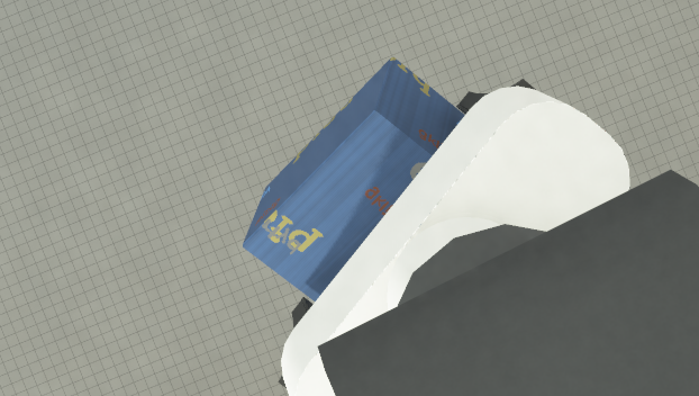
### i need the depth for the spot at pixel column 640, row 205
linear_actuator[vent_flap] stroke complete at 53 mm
That's 351 mm.

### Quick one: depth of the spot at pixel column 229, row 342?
It's about 1629 mm away.

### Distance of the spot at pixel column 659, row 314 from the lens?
Roughly 328 mm.

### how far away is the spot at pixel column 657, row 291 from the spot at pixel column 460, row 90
That's roughly 1311 mm.

